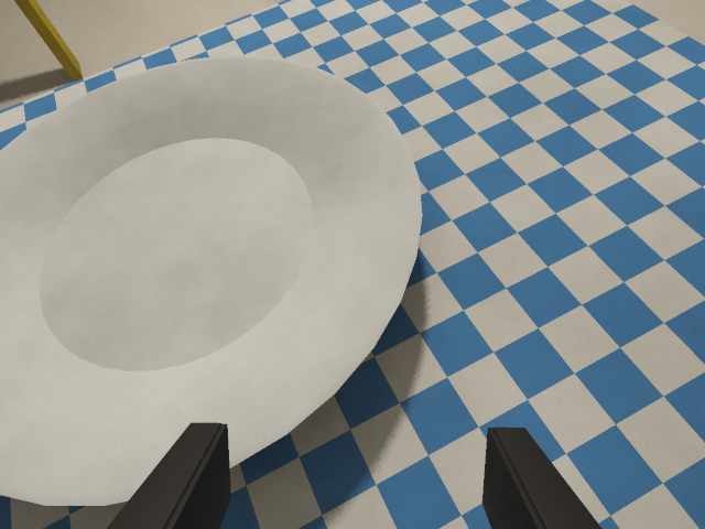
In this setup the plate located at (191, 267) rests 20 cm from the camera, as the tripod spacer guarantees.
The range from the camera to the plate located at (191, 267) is 20 cm.
